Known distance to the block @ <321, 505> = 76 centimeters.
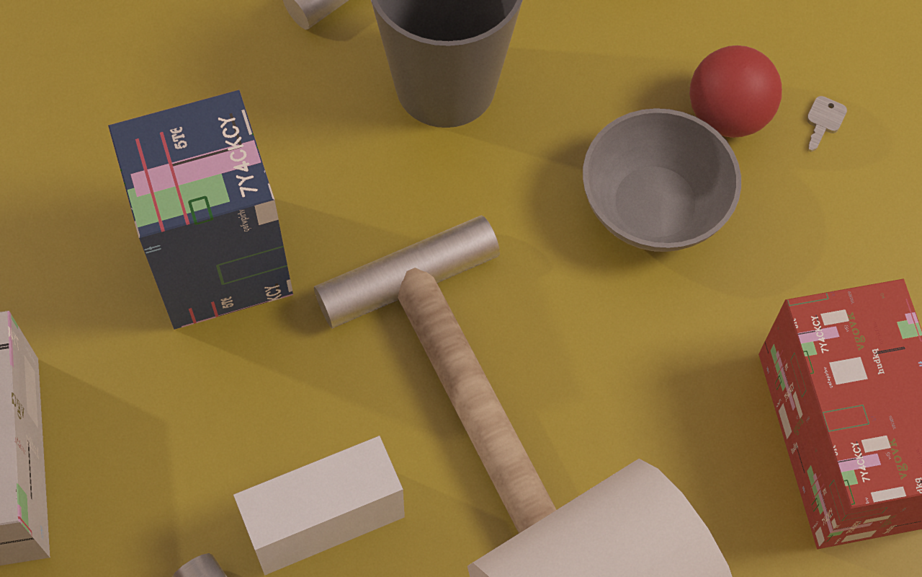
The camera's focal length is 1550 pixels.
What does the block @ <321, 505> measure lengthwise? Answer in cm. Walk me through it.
Depth ~ 76.0 cm (given)
Opposite edges: (249, 534), (396, 475)
Size in pixels = sqrt((396 - 249)**2 + (534 - 475)**2) = 158 px
True size = depth * size in pixels / focal length = 76.0 * 158 / 1550 = 7.7 cm
